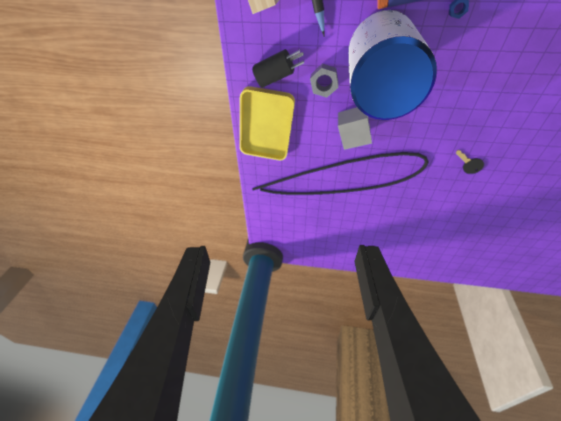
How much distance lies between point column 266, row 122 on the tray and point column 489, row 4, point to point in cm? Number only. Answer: 28
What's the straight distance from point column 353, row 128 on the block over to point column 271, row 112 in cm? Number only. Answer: 11.9
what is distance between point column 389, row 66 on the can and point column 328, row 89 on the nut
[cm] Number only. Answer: 12.6
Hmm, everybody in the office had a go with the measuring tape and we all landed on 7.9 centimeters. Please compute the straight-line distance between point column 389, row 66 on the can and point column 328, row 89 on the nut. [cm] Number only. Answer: 7.9
